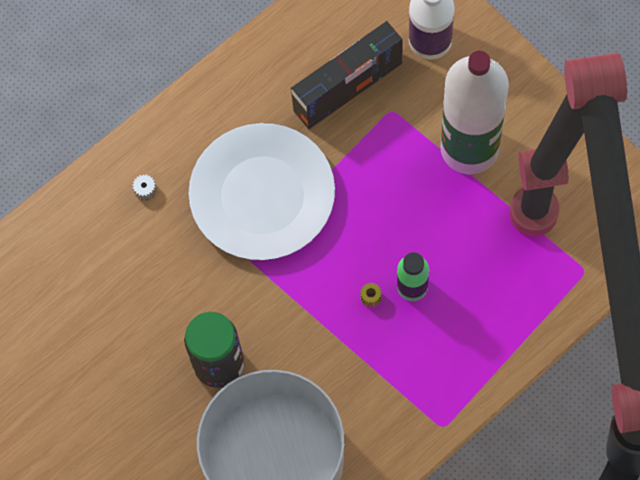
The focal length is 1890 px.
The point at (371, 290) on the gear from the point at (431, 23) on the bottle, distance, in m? about 0.4 m
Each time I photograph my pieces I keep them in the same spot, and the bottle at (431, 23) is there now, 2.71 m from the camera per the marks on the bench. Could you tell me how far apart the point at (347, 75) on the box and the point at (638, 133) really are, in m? about 0.87 m
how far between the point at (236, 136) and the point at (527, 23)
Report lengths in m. about 0.91 m
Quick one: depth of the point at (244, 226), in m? about 2.74 m
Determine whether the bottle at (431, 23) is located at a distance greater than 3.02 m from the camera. no
